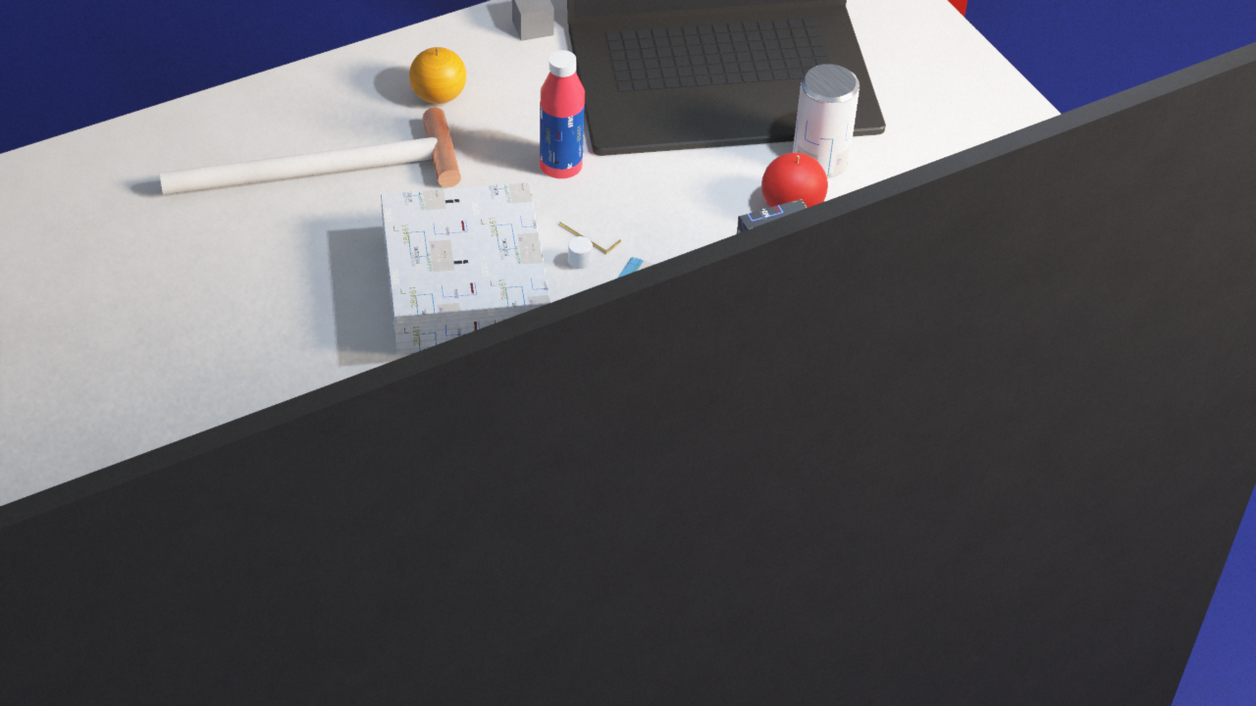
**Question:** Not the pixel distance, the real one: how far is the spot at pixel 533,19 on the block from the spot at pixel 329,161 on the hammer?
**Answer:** 0.34 metres

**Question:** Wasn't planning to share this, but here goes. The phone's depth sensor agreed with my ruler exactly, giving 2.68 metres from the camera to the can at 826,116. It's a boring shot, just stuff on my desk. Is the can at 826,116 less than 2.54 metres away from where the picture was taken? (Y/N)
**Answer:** N

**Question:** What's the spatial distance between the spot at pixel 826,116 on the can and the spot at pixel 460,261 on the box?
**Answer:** 0.49 metres

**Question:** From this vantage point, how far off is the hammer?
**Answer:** 2.72 metres

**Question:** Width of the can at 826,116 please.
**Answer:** 0.07 metres

